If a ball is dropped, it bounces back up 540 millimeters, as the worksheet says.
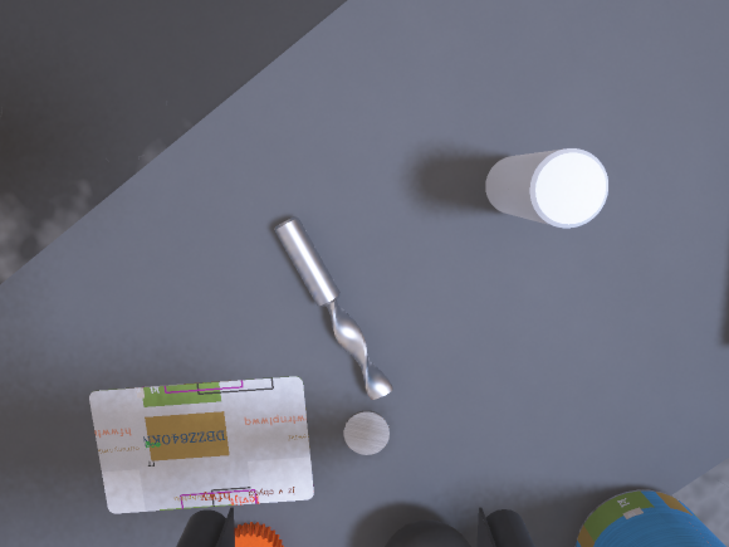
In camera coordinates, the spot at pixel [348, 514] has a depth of 241 millimeters.
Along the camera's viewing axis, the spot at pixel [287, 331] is 228 millimeters out.
